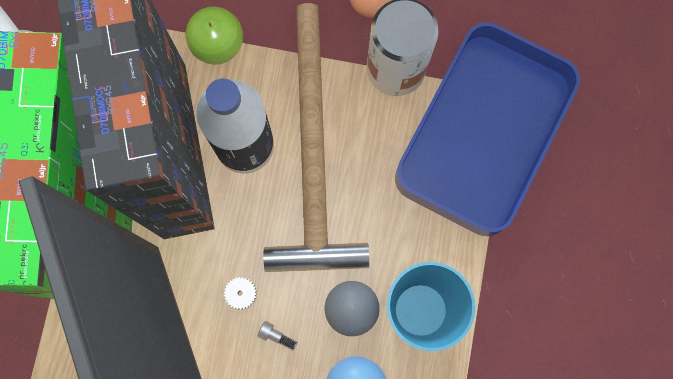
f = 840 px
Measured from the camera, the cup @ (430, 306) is 89 cm away.
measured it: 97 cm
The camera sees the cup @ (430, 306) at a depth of 97 cm.
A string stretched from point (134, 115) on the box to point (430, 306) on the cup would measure 44 cm.
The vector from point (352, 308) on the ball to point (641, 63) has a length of 47 cm.
